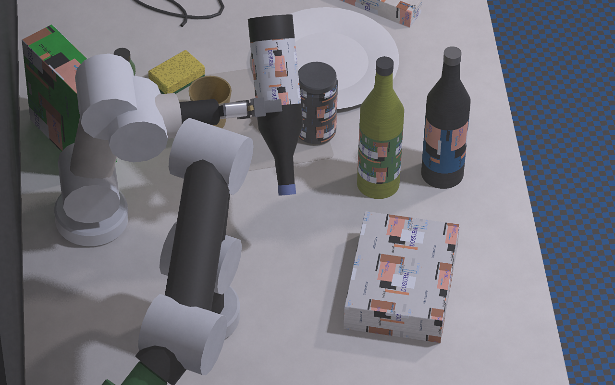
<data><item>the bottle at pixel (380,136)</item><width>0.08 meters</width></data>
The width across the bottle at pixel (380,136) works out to 0.08 meters.
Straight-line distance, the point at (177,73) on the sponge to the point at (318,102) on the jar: 0.33 meters.
